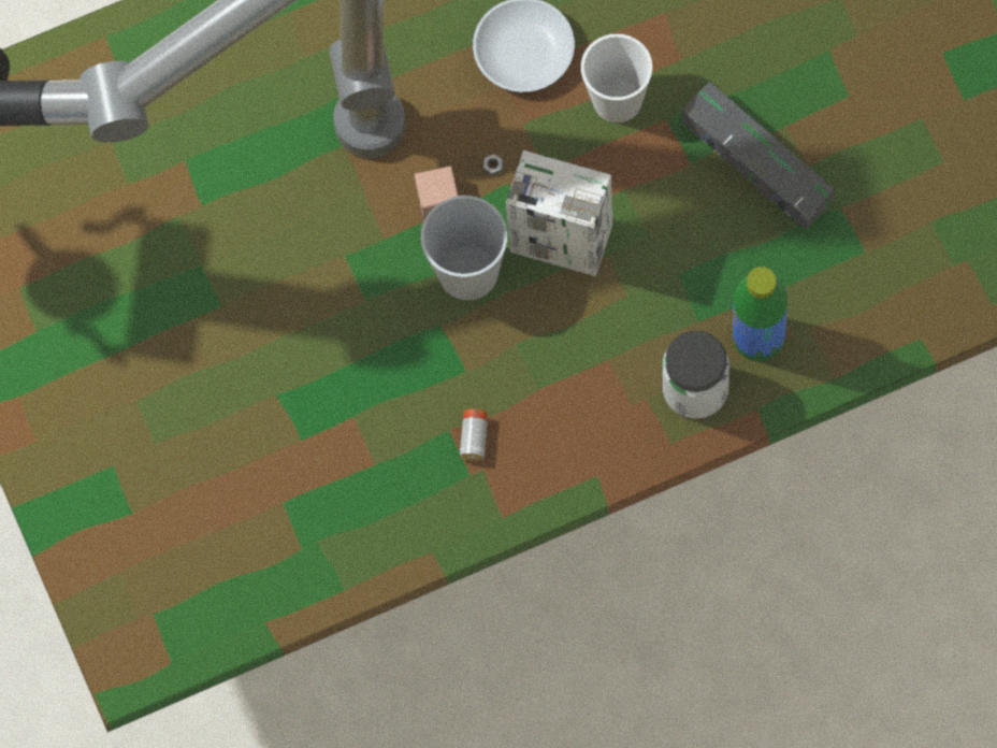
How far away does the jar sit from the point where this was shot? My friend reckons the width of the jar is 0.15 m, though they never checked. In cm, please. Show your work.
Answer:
Physical size ≈ 6.9 cm
Opposite edges: (663, 374), (728, 374)
Size in the image = 728 − 663 = 65 px
Focal length ≈ 5030 px
Distance = focal length × physical size ÷ size in the image = 5030 × 6.9 ÷ 65 = 534.0 cm
